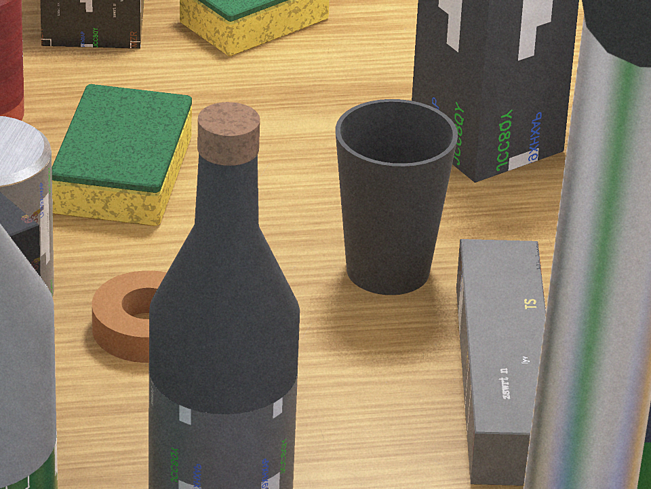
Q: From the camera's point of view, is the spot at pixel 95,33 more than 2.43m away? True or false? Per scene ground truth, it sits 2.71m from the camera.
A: true
